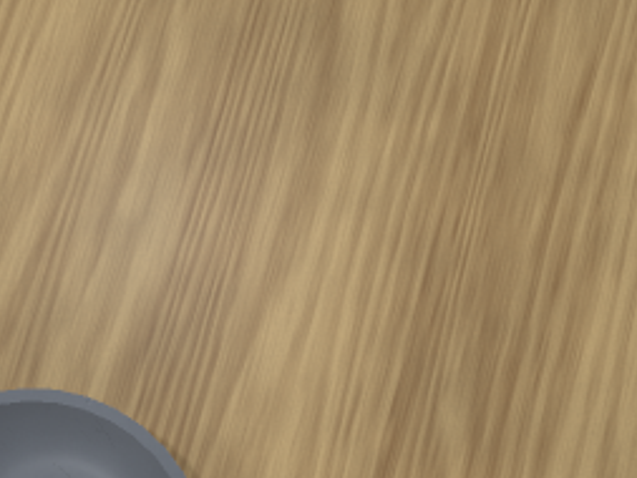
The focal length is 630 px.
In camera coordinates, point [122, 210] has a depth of 16.8 cm.
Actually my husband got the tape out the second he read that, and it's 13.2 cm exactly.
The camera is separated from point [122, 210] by 13.2 cm.
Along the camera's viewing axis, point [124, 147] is 13.5 cm out.
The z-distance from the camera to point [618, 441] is 13.5 cm.
